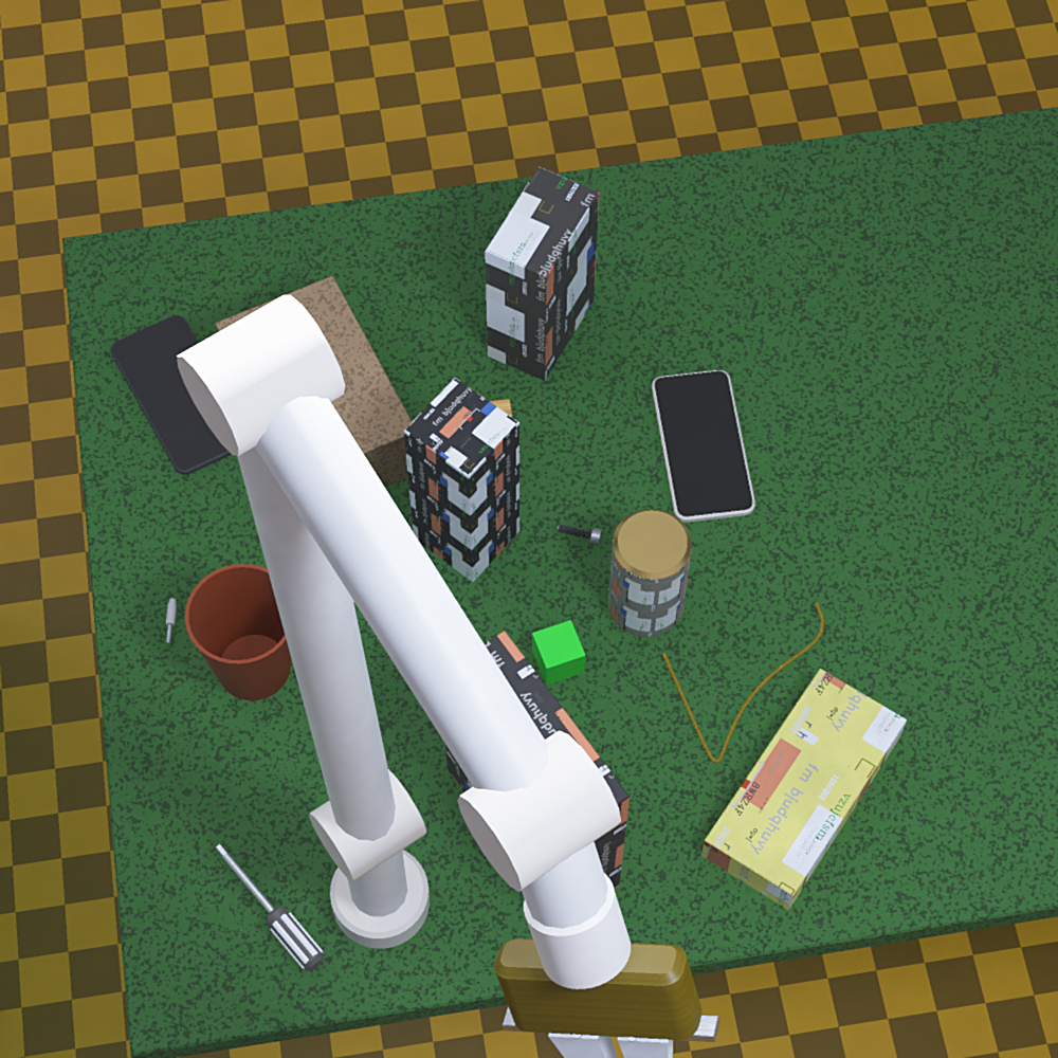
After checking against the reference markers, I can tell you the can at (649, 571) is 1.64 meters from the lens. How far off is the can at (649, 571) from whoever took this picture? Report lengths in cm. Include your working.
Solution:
Depth ≈ 164.0 cm, as given
No estimate is needed, so the answer is 164.0 cm.
